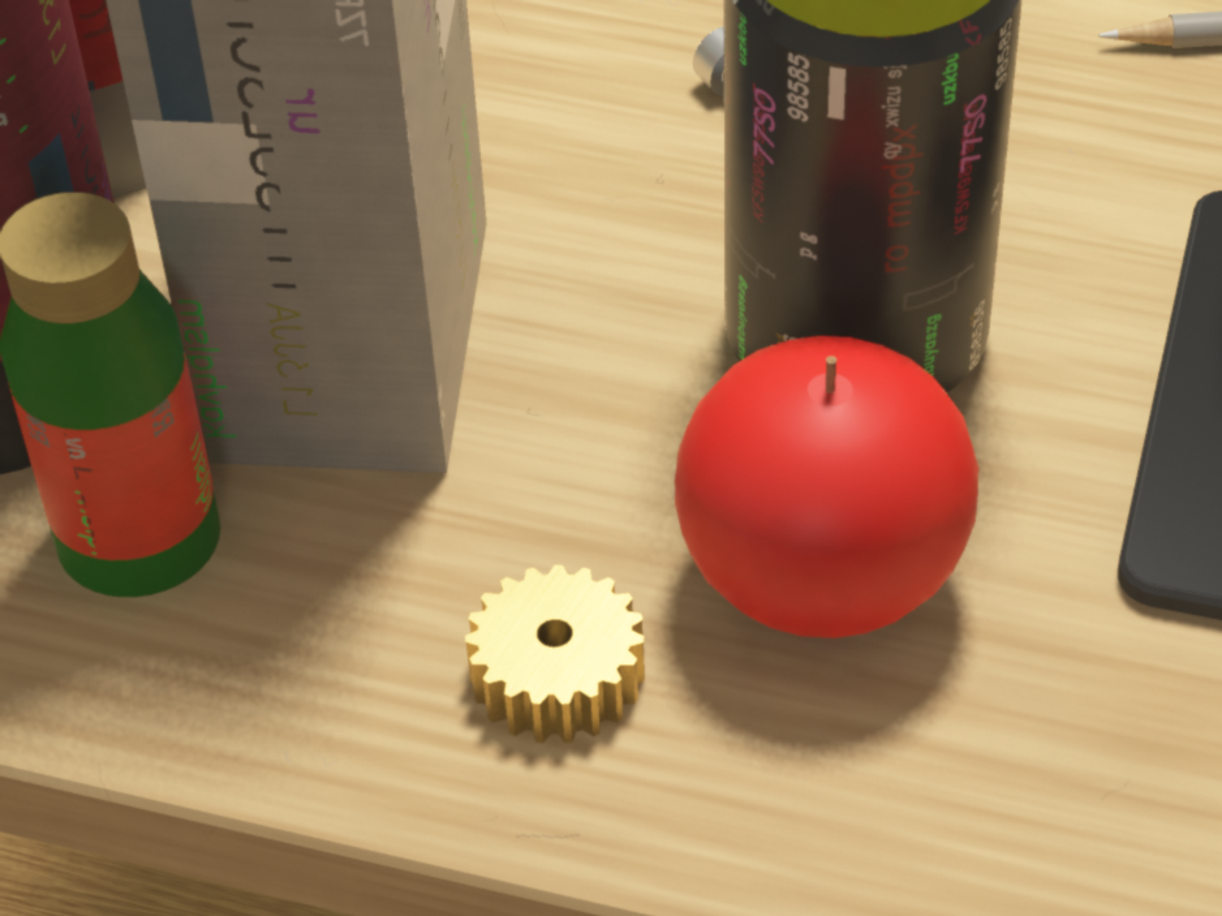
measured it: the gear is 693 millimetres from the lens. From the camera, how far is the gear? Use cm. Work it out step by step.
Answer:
Distance from the camera = 69.3 cm (given)
There's nothing to calculate: the depth is 69.3 cm.
